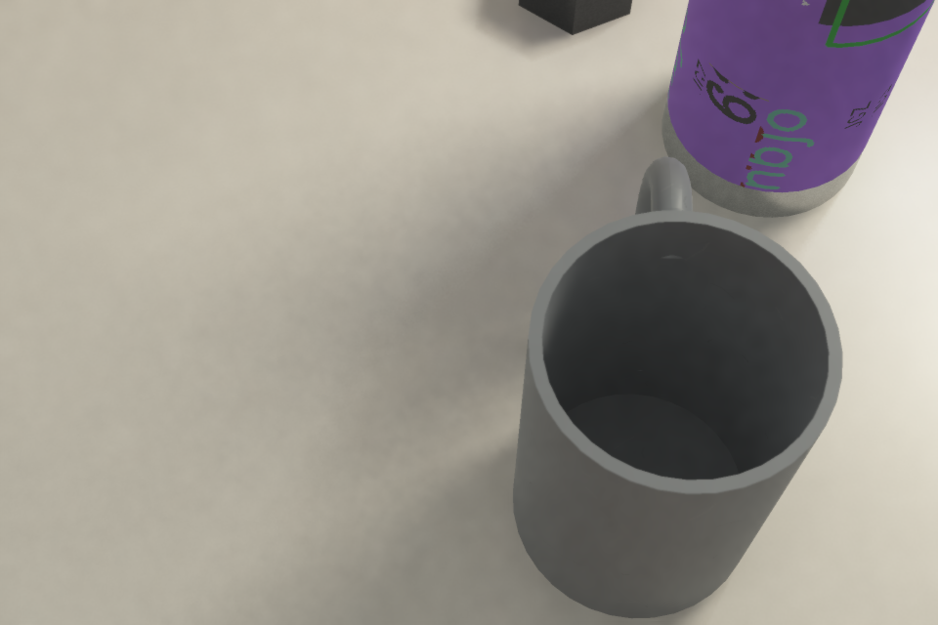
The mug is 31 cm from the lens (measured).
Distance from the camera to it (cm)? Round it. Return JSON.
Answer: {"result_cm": 31}
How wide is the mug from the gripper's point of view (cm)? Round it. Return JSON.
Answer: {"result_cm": 5}
